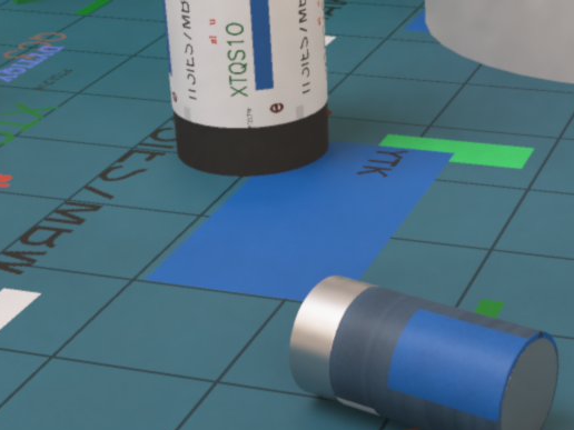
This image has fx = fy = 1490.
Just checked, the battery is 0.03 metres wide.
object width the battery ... 0.03 metres
